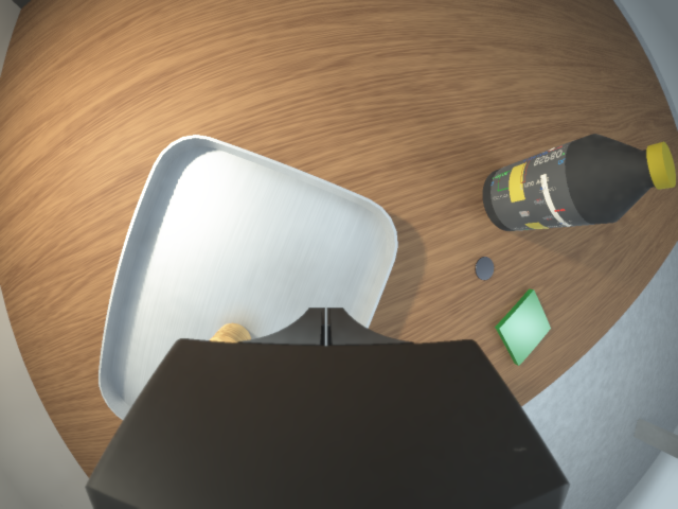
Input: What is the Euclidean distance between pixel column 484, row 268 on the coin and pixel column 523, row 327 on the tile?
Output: 90 millimetres
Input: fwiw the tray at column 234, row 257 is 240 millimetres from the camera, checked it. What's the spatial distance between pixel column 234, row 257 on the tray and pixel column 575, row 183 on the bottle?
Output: 277 millimetres
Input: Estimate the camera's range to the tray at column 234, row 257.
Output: 240 millimetres
